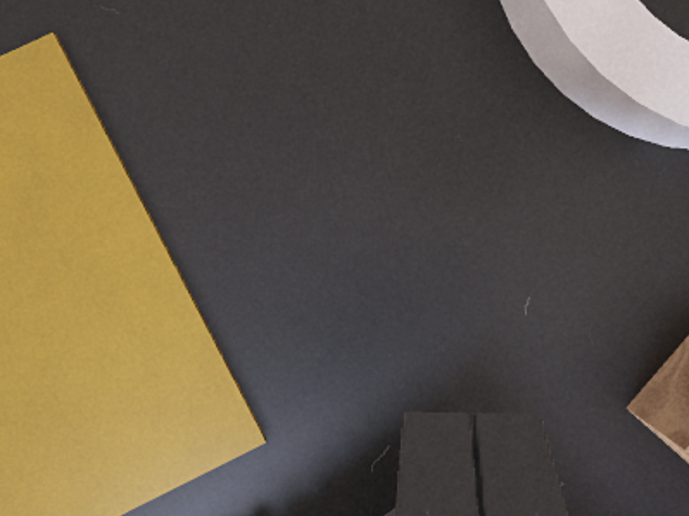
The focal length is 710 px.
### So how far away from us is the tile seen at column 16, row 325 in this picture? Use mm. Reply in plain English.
158 mm from the camera.

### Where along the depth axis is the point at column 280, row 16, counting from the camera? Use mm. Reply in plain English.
It's roughly 155 mm from the lens.

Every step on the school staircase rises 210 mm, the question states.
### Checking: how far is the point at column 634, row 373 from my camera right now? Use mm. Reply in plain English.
That's 162 mm.

